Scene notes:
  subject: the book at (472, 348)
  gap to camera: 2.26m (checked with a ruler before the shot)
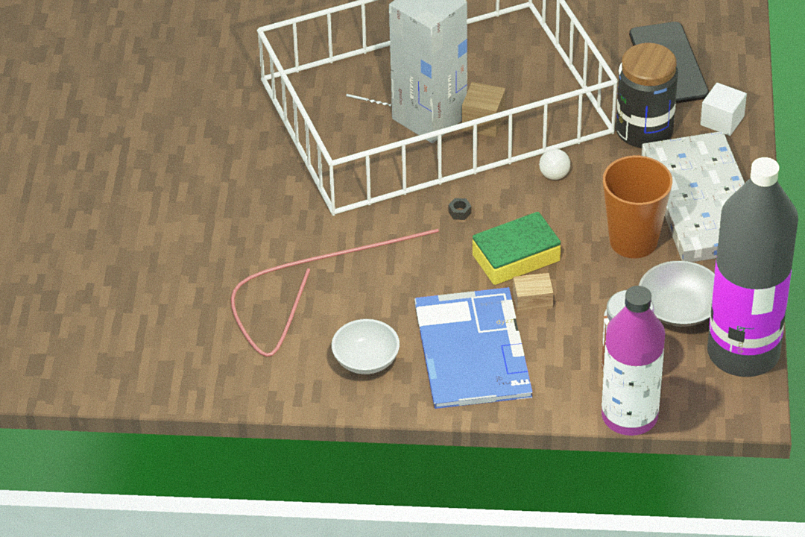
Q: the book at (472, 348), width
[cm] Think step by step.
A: Distance = 226.0 cm (given)
Opposite edges: (425, 356), (520, 339)
Apparent size = sqrt((520 - 425)^2 + (356 - 339)^2) = 97 px
Focal length ≈ 2580 px
Real size = distance * apparent size / focal length = 226.0 * 97 / 2580 = 8.5 cm
